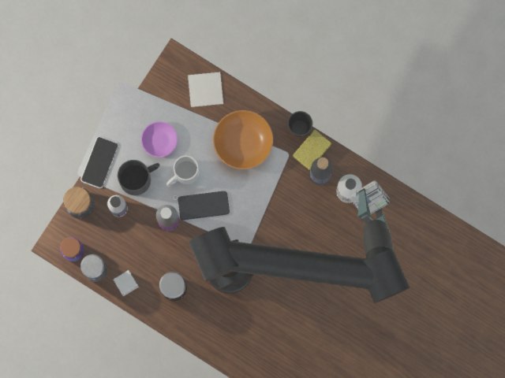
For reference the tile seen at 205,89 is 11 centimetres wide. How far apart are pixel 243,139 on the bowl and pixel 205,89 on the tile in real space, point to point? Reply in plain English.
I get 22 centimetres.
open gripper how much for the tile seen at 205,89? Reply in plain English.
From what you told me, 11 centimetres.
